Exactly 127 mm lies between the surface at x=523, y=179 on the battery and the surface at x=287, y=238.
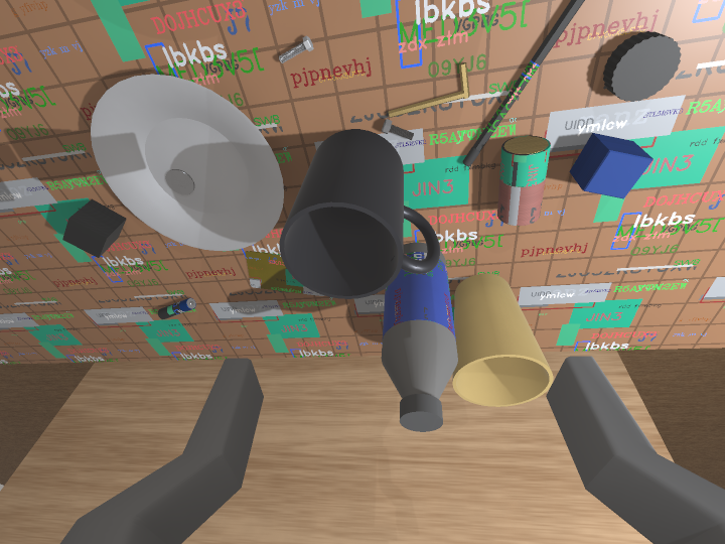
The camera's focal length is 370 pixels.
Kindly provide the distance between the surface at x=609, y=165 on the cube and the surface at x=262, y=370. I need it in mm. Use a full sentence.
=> Taking depth into account, the surface at x=609, y=165 on the cube and the surface at x=262, y=370 are 542 mm apart.
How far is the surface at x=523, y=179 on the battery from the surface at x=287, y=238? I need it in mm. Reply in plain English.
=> Straight-line distance, the surface at x=523, y=179 on the battery to the surface at x=287, y=238: 127 mm.
